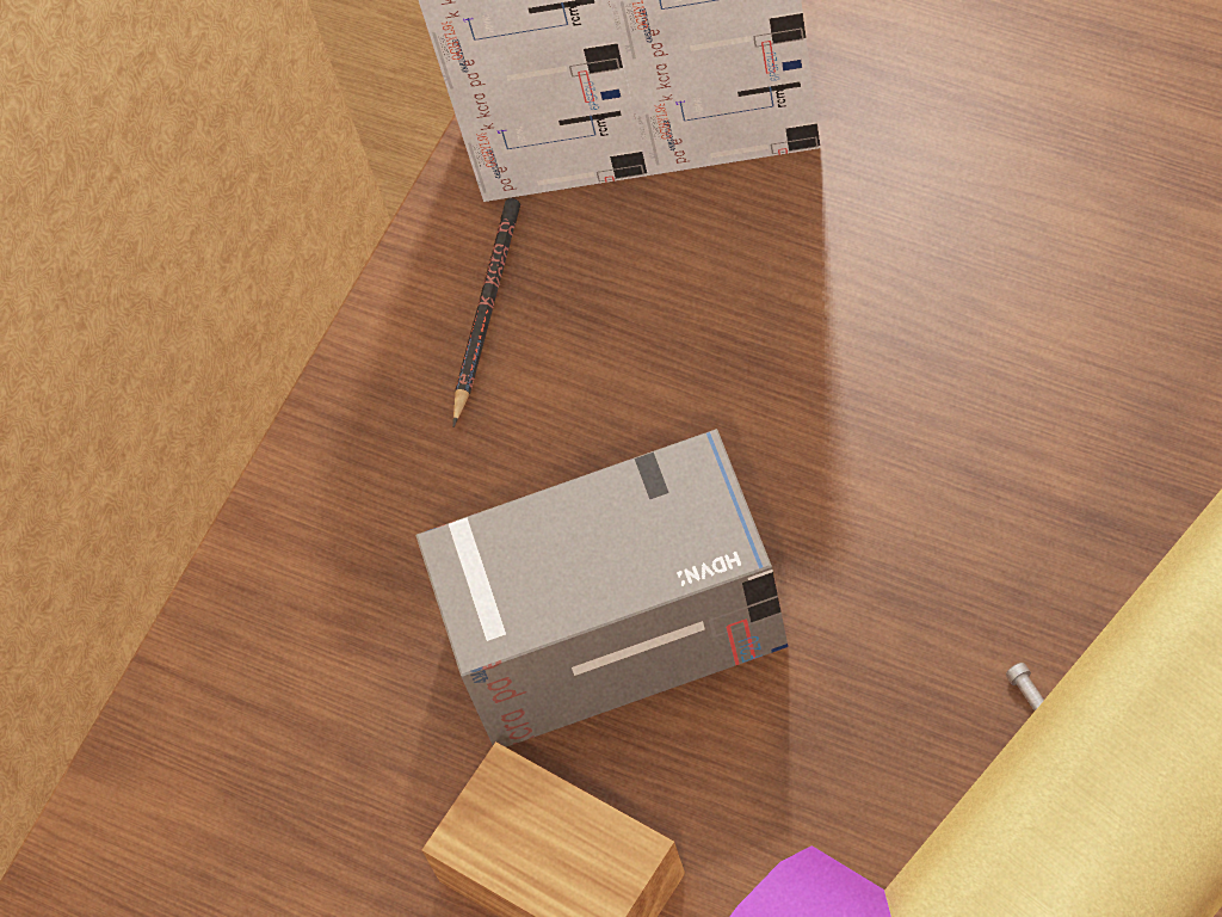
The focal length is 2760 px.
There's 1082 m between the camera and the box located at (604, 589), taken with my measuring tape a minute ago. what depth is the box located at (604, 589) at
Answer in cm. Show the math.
1082 m can't be right, so I'll go by the picture.
Physical size ≈ 12.7 cm
Endpoints: (451, 644), (758, 536)
Size in pixels = sqrt((758 - 451)^2 + (644 - 536)^2) = 325 px
Distance from the camera = focal length * physical size / size in pixels = 2760 * 12.7 / 325 = 107.9 cm
